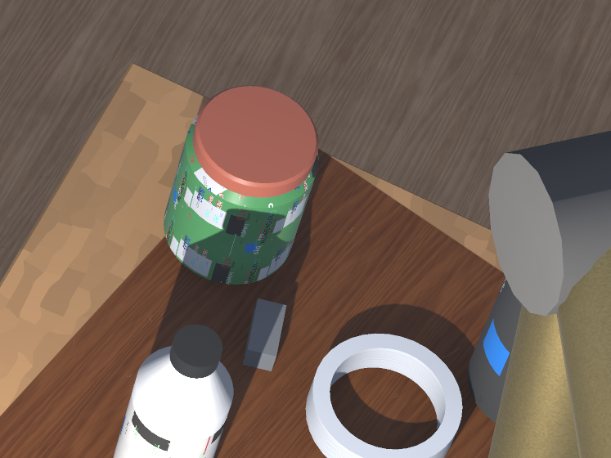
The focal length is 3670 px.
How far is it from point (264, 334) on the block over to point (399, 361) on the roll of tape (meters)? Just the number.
0.09

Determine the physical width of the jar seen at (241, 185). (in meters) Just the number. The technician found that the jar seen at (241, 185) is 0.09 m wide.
0.09

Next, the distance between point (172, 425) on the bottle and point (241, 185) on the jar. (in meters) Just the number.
0.2

